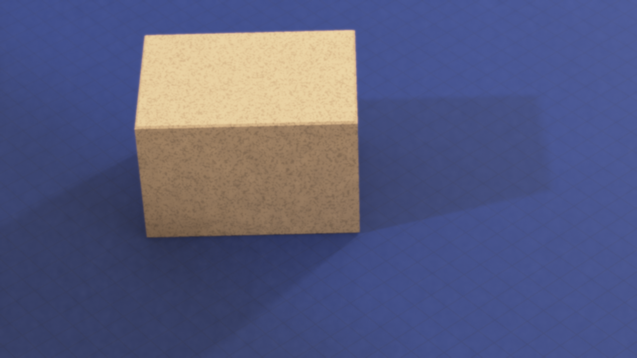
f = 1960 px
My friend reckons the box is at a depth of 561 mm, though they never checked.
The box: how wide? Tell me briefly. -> The box: about 84 mm.
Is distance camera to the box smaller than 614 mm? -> No
